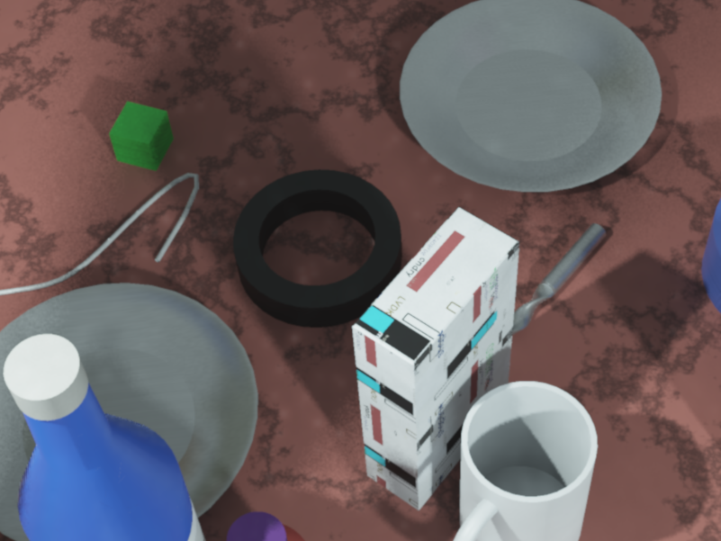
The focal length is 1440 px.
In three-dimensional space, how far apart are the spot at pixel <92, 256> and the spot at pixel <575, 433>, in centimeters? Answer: 35.6 cm
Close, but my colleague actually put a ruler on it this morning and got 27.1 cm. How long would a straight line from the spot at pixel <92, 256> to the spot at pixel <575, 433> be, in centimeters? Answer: 27.1 cm
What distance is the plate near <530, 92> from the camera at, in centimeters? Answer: 77.6 cm
